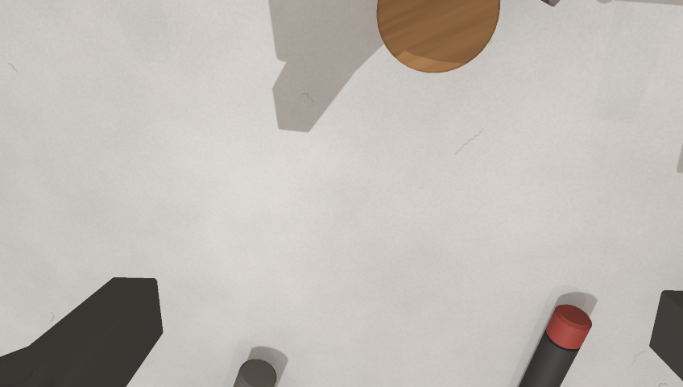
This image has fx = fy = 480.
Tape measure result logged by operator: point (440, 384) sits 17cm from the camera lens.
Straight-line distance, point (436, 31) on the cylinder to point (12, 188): 14.7cm.
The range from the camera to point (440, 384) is 17cm.
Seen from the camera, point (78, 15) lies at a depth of 13cm.
